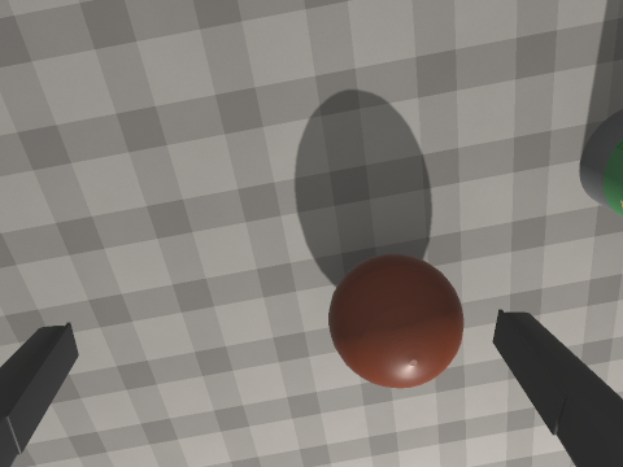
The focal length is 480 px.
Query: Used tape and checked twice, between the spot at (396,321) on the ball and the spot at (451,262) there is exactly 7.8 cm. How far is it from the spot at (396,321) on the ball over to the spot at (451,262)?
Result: 7.8 cm
